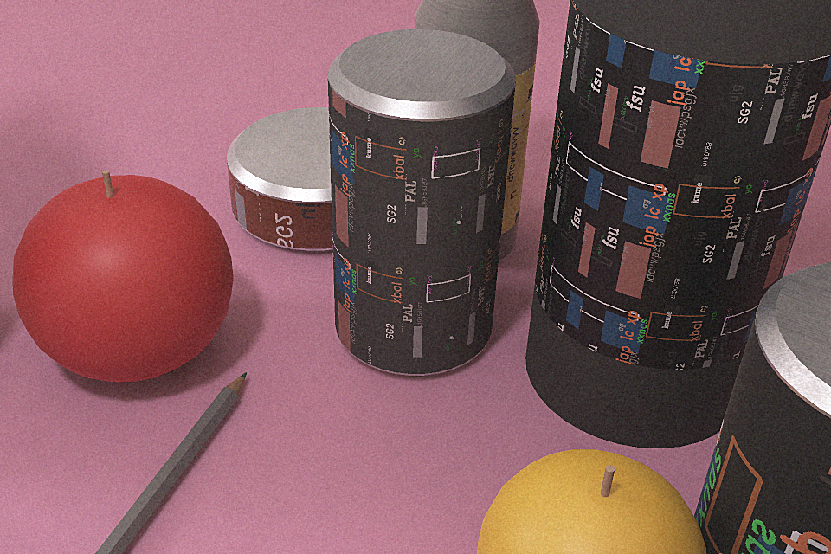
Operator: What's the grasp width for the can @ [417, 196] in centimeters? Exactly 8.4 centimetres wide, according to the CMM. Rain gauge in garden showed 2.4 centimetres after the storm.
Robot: No need to estimate: it's 8.4 centimetres.
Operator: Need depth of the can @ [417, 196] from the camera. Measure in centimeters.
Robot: That's 45.4 centimetres.
